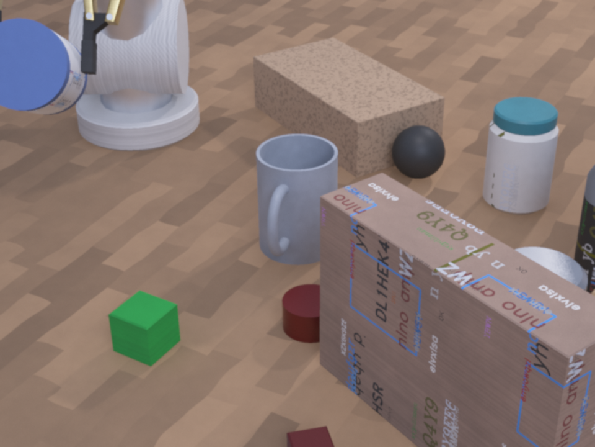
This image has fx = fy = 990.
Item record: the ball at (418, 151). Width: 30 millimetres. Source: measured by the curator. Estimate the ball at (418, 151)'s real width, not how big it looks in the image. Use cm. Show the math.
Actual span ≈ 3.0 cm (from the question)
There's nothing to calculate: the width is 3.0 cm.
